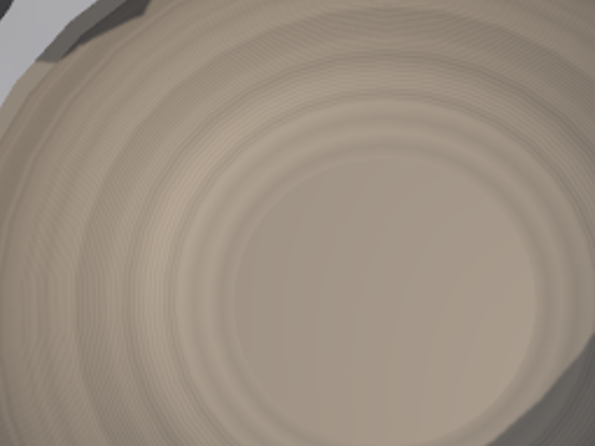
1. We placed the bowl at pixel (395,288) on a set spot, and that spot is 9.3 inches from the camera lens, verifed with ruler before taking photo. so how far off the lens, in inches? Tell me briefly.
The depth is 9.3 inches.
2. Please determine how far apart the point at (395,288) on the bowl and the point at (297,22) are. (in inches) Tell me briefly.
I get 2.6 inches.
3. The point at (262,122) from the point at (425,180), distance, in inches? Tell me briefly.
Straight line: 1.5 inches.
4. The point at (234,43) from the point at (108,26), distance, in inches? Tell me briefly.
I get 1.3 inches.
